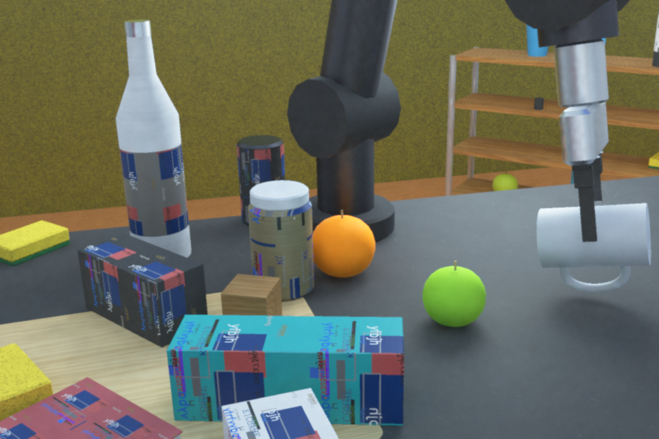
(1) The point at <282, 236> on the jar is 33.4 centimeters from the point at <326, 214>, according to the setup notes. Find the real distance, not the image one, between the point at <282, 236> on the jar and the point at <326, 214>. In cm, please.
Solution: 33.4 centimeters
